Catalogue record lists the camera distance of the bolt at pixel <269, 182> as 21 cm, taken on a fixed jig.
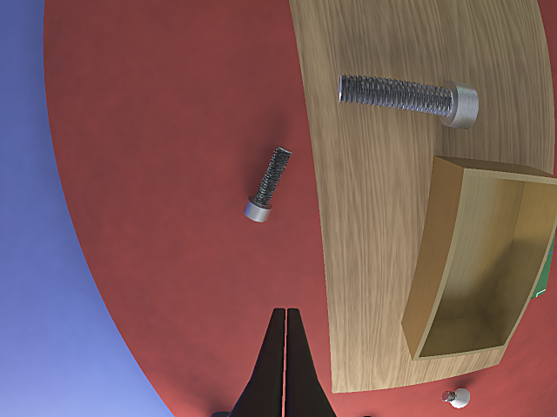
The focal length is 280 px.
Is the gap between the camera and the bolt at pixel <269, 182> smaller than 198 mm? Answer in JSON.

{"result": false}

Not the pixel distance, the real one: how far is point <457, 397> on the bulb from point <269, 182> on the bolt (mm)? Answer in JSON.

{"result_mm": 386}

